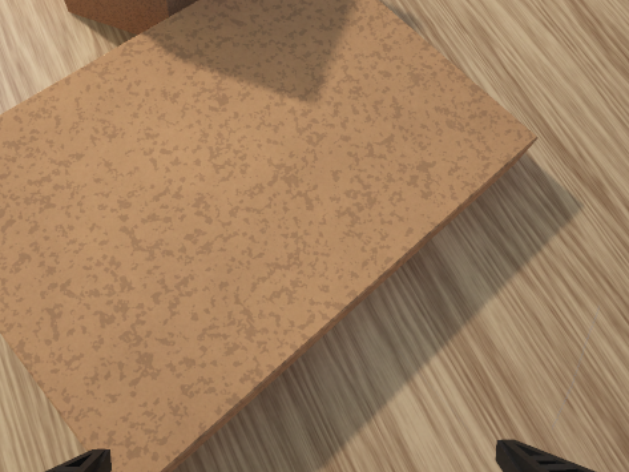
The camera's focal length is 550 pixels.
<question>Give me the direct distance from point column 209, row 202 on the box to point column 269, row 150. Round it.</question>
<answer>3 cm or so.</answer>
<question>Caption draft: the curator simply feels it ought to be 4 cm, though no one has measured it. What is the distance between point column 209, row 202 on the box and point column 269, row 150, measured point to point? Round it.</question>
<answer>Close to 3 cm.</answer>
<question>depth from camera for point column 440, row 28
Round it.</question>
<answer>About 30 cm from the camera.</answer>
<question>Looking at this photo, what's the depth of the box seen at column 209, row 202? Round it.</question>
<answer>The camera is 22 cm from the box seen at column 209, row 202.</answer>
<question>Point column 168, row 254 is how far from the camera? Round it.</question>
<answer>Around 21 cm.</answer>
